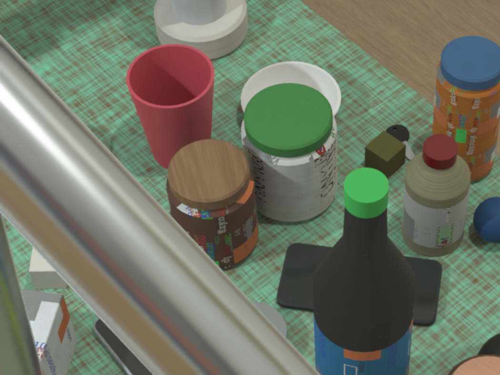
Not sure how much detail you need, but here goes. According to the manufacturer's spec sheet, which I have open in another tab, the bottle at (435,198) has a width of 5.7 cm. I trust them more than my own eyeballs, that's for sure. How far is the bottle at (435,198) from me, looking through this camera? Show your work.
Actual size: about 5.7 cm (given)
Endpoints: (404, 192), (468, 198)
Size in the image = sqrt((468 - 404)^2 + (198 - 192)^2) = 64 px
Focal length: about 1280 px
Distance from the camera = focal length * actual size / size in the image = 1280 * 5.7 / 64 = 114.0 cm
